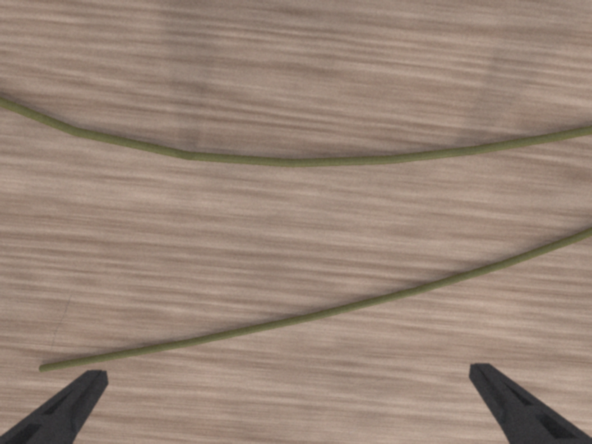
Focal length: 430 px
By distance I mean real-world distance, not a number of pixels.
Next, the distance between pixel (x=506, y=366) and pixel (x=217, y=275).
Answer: approx. 13.3 centimetres
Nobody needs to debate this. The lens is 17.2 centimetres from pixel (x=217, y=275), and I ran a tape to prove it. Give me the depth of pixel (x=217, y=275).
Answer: 17.2 centimetres
